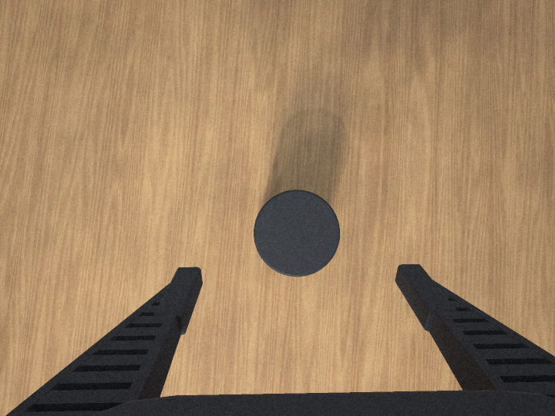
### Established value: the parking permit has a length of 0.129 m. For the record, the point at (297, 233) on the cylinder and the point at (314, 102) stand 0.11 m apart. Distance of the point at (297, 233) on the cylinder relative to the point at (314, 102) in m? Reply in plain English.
It's 0.11 m.

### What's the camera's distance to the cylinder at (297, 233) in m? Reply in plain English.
Depth: 0.155 m.

